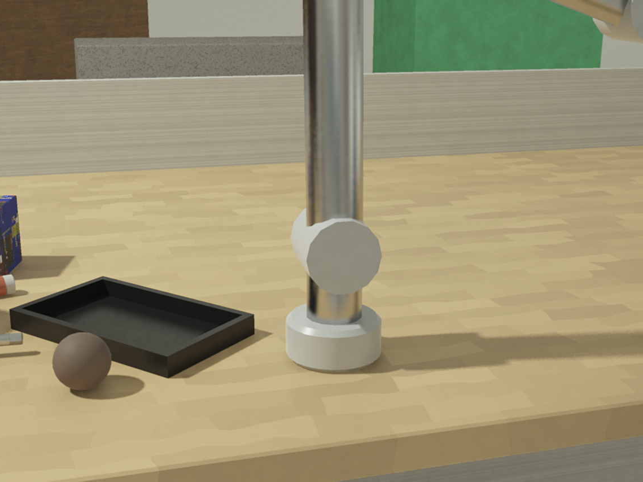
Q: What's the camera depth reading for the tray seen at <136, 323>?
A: The tray seen at <136, 323> sits about 0.82m away.
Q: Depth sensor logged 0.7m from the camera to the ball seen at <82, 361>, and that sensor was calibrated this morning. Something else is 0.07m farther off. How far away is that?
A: It works out to 0.77m.
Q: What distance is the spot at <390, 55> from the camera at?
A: The depth is 3.916m.
